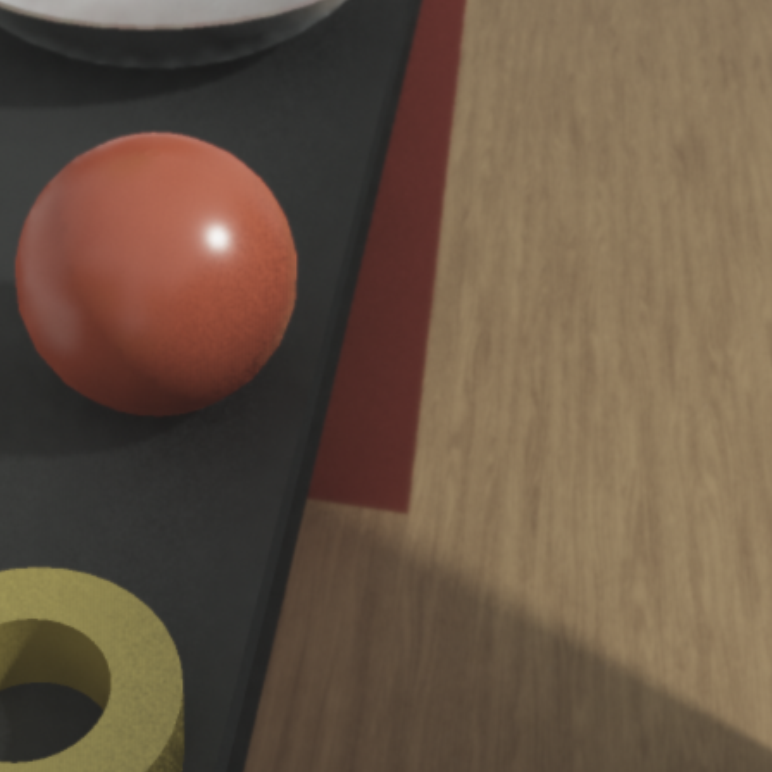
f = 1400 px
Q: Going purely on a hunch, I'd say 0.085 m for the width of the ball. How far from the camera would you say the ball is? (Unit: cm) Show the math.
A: Physical size: about 6.3 cm
Edge pixels: (16, 273), (295, 273)
Size in the image = 295 - 16 = 279 px
Depth = focal length * physical size / size in the image = 1400 * 6.3 / 279 = 31.6 cm
